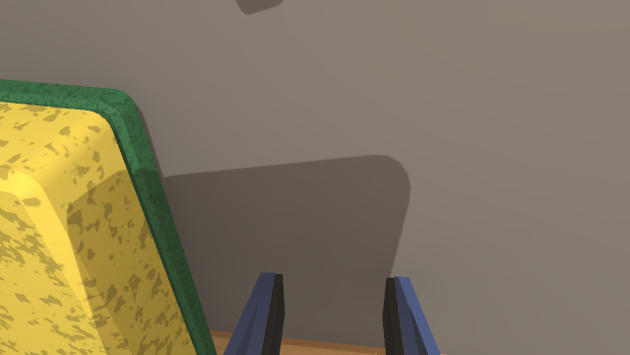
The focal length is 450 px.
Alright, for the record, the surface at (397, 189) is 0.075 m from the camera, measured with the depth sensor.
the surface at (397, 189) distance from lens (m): 0.075
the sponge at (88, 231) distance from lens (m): 0.066
